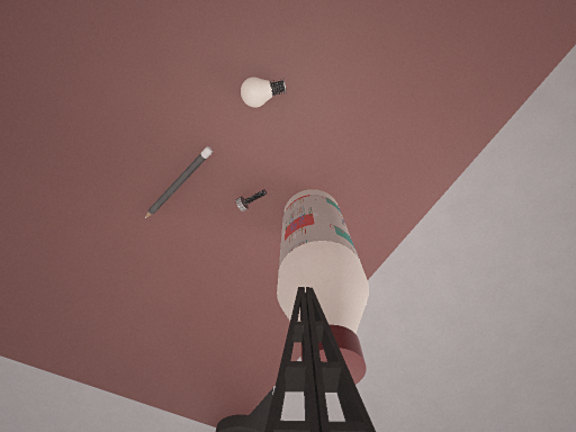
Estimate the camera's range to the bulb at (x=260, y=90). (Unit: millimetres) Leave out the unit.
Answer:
211
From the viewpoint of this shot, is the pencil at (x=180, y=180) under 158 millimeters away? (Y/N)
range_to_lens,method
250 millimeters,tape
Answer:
N.
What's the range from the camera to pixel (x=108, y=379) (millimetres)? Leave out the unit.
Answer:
385
